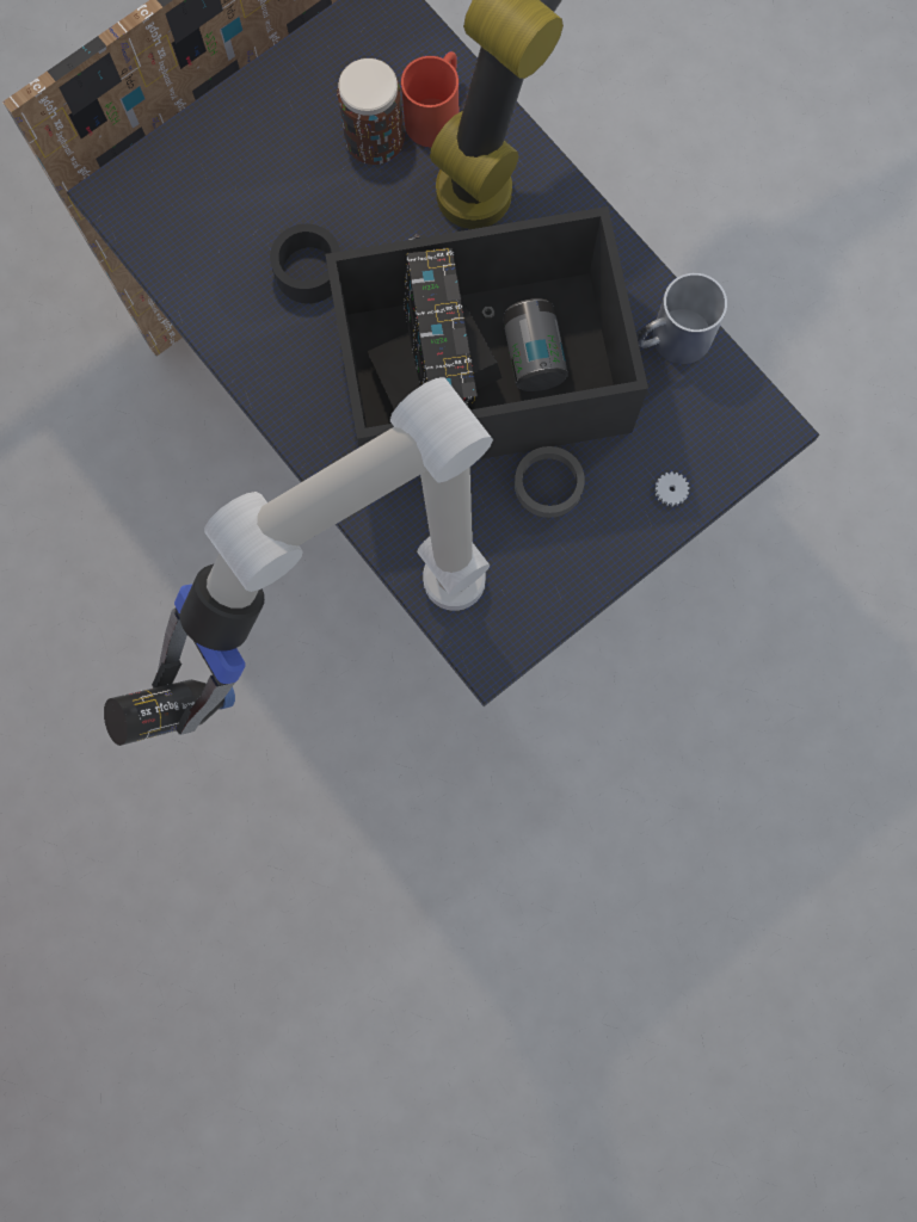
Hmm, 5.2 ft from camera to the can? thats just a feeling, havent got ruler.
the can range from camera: 5.9 ft
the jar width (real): 0.3 ft
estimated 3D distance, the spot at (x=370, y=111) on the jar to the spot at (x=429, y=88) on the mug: 0.6 ft
